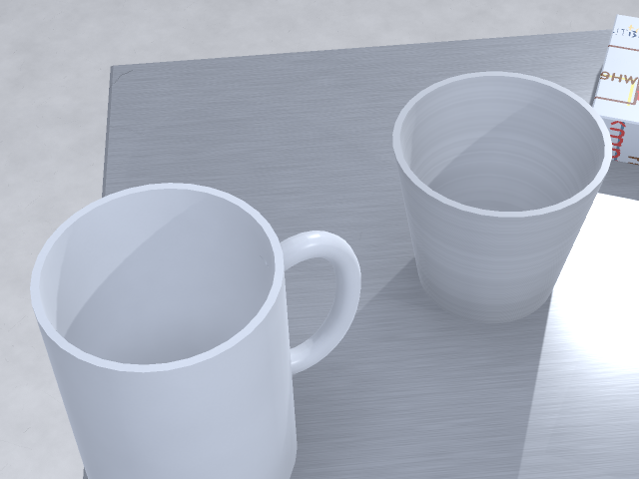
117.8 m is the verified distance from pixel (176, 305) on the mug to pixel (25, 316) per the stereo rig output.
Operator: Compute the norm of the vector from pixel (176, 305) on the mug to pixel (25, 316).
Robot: It looks closer to 117.8 centimeters, so I'd double-check that 117.8 m.
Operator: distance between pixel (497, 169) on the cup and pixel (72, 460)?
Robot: approximately 102.5 centimeters
